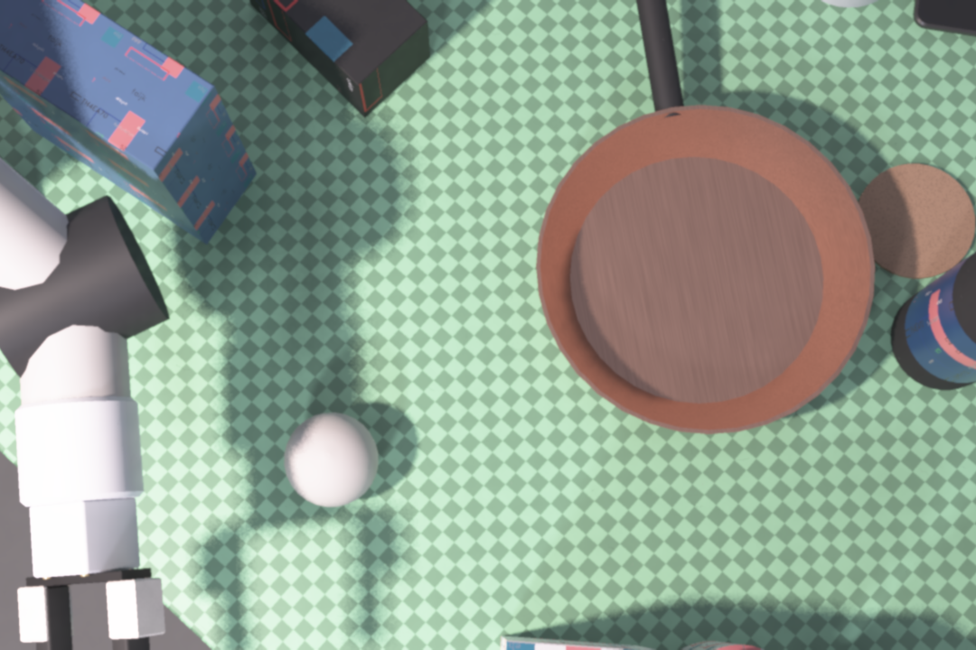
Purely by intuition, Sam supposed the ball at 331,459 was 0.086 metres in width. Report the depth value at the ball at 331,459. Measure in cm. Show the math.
Actual size ≈ 6.5 cm
Endpoints: (298, 426), (364, 492)
Apparent size = √((364 - 298)² + (492 - 426)²) = 93 px
Focal length ≈ 1580 px
Depth = focal length × actual size / apparent size = 1580 × 6.5 / 93 = 110.4 cm
